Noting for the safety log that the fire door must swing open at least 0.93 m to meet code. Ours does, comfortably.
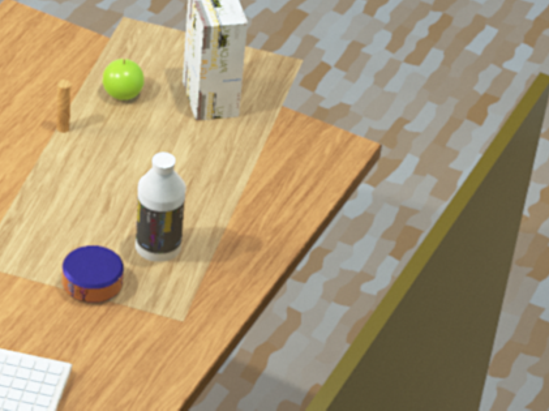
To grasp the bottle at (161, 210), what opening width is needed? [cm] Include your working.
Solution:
Distance from the camera ≈ 267.0 cm
Endpoints: (137, 206), (182, 208)
Size in the image = √((182 - 137)² + (208 - 206)²) = 45 px
Focal length ≈ 1940 px
True size = distance from the camera · size in the image / focal length = 267.0 · 45 / 1940 = 6.2 cm
